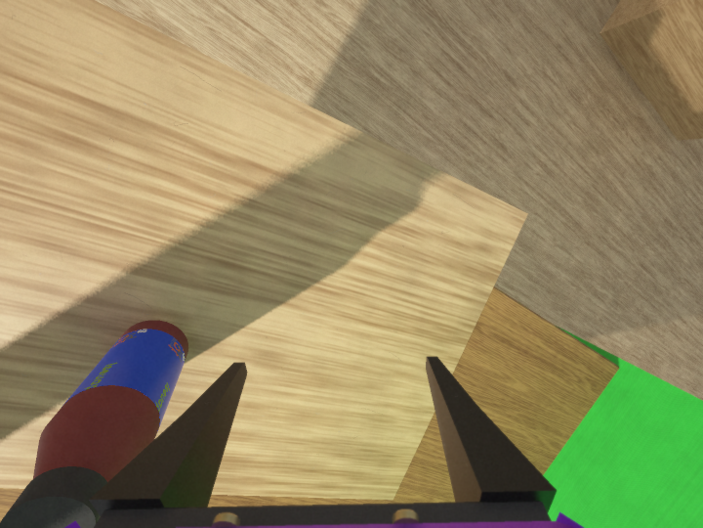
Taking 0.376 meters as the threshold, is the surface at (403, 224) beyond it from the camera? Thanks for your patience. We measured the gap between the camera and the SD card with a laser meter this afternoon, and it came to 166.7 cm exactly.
no
